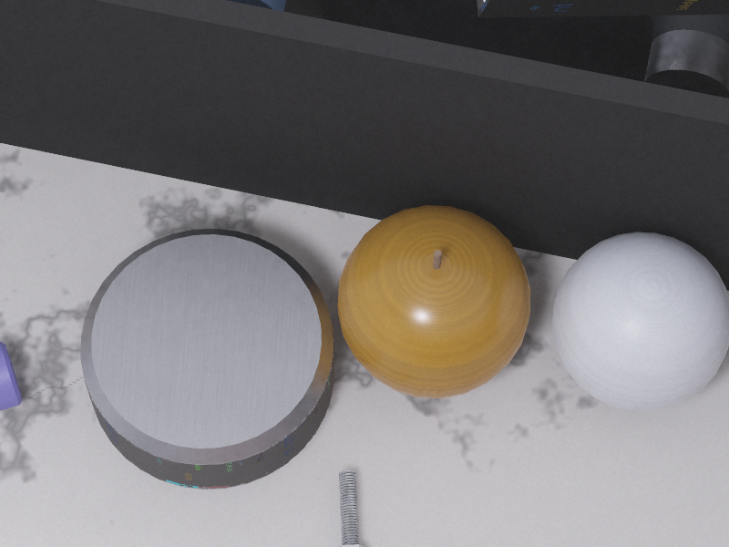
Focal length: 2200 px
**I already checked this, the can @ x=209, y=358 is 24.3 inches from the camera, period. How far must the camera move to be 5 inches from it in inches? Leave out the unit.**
19.3

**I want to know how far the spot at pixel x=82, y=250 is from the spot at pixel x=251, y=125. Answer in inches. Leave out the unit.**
2.9

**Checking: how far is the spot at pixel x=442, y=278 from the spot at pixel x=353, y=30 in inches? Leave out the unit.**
2.9

